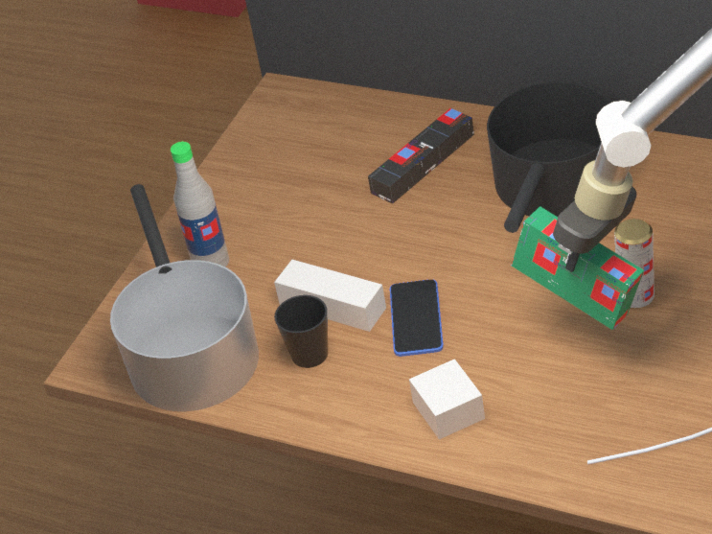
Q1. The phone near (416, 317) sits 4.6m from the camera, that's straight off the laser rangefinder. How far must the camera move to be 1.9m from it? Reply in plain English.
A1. Going by the figure you gave, it's 2.7m.

